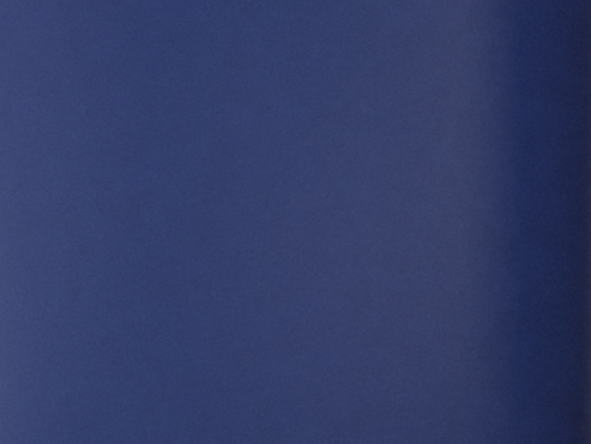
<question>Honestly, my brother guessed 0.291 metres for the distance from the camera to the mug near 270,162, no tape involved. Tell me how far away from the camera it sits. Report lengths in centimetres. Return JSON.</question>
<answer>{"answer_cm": 21.3}</answer>
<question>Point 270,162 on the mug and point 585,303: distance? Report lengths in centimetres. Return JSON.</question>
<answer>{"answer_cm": 4.7}</answer>
